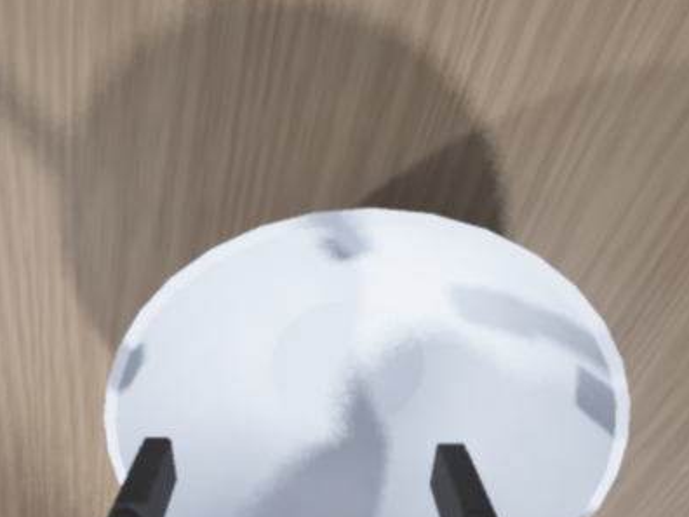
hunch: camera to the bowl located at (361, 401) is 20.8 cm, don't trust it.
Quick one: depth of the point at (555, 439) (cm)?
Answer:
14.9 cm.
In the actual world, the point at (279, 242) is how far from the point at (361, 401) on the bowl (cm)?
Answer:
8 cm.
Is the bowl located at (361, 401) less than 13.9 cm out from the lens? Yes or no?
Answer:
No.
